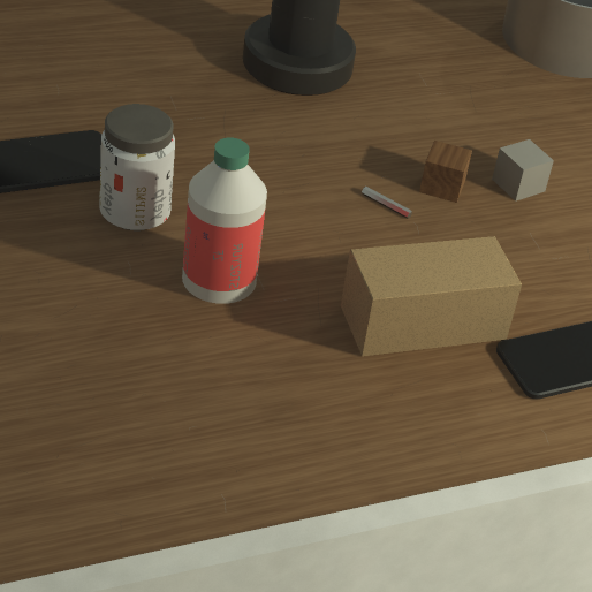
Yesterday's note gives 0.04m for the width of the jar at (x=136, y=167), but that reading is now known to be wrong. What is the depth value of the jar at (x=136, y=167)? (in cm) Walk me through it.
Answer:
Physical span ~ 6.6 cm
Endpoints: (100, 165), (172, 168)
Span in pixels = sqrt((172 - 100)**2 + (168 - 165)**2) = 72 px
Focal length ~ 1470 px
Depth = focal length * physical span / span in pixels = 1470 * 6.6 / 72 = 134.8 cm
